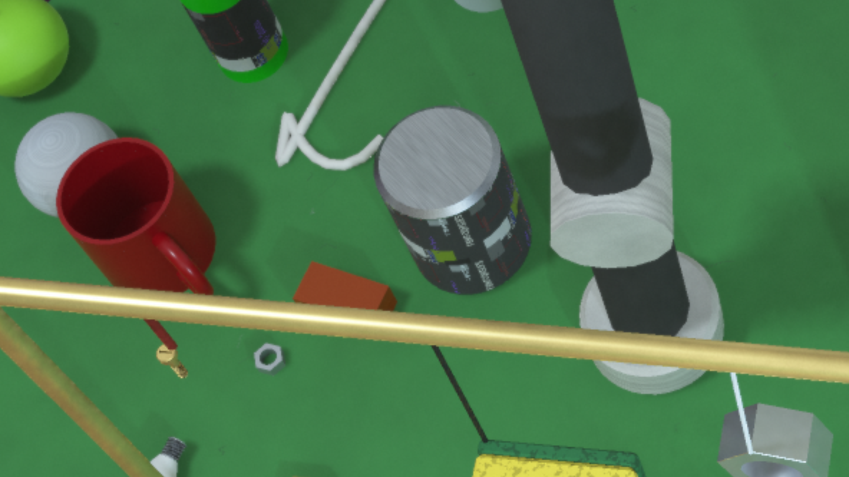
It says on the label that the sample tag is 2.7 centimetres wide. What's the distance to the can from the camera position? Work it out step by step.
Real size ~ 7.1 cm
Edge pixels: (397, 228), (509, 172)
Size in pixels = sqrt((509 - 397)**2 + (228 - 172)**2) = 125 px
Focal length ~ 2010 px
Depth = focal length * real size / size in pixels = 2010 * 7.1 / 125 = 114.2 cm
